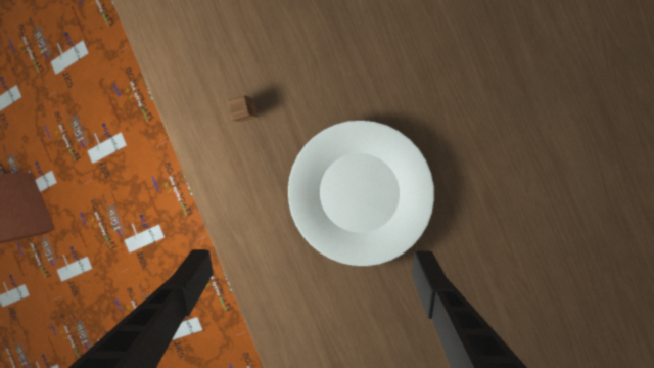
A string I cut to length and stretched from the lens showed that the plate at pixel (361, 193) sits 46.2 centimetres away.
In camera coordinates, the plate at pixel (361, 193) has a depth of 46.2 centimetres.
